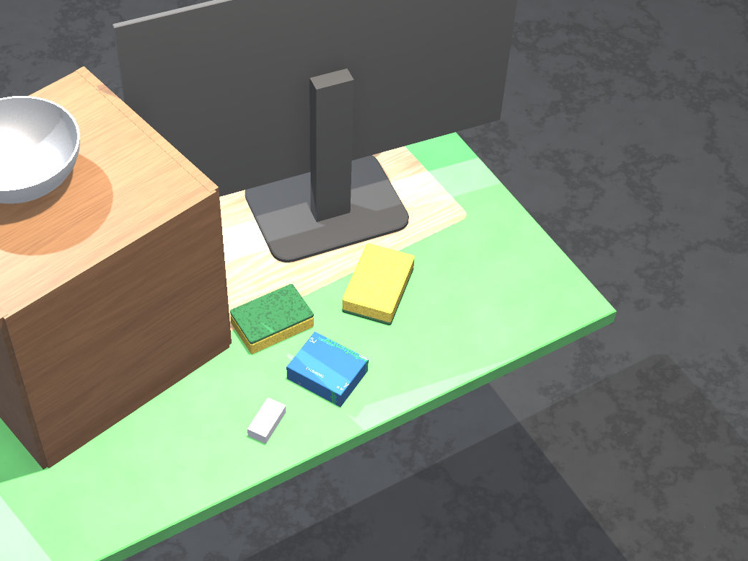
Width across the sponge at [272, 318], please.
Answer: Probably around 0.07 m.
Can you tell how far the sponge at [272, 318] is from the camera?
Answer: Approximately 1.83 m.
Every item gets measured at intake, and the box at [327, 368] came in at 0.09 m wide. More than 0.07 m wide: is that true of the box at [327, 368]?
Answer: Yep.
